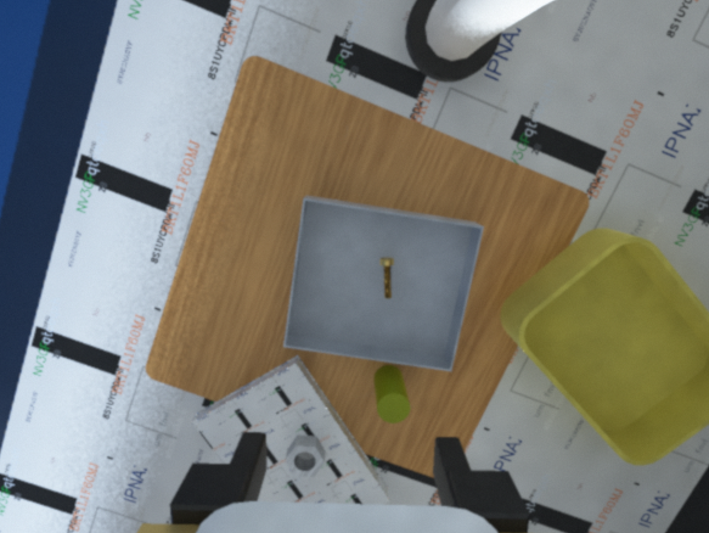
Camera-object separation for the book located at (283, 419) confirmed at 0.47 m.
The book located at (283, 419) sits 0.47 m from the camera.
